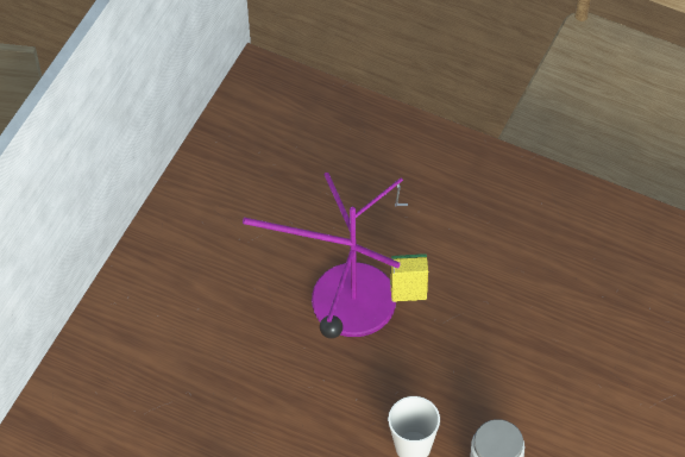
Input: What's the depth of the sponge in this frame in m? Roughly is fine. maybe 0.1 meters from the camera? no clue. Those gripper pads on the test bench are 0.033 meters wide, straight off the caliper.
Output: 3.4 meters
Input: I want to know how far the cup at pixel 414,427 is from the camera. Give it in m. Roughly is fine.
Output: 3.4 meters
